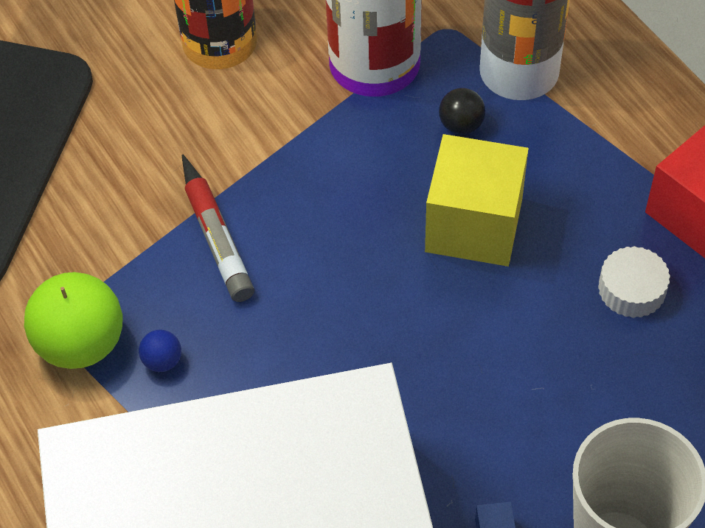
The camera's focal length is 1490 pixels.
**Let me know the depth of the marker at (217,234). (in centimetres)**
102.6

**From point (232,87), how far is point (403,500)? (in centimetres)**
40.7

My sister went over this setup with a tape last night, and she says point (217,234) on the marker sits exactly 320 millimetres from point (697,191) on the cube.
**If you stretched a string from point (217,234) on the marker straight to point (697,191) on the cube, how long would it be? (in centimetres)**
32

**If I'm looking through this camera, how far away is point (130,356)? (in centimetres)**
97.4

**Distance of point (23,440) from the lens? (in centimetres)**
94.4

